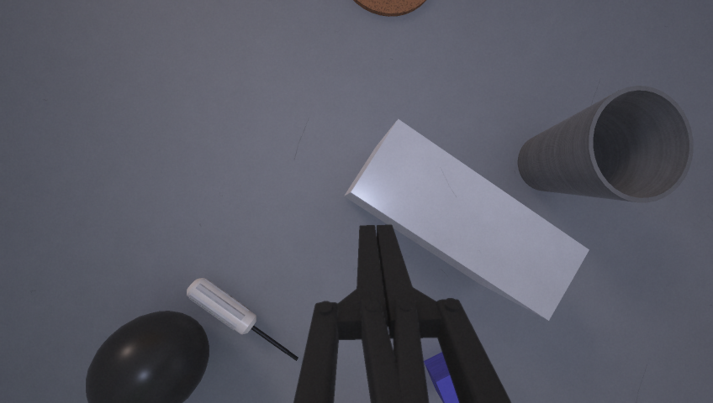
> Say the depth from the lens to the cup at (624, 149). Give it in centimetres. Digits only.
21
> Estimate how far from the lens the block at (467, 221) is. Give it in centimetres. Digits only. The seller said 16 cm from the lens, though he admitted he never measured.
16.2
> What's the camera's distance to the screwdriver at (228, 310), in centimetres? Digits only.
20.6
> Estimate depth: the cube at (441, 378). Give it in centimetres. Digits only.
21.2
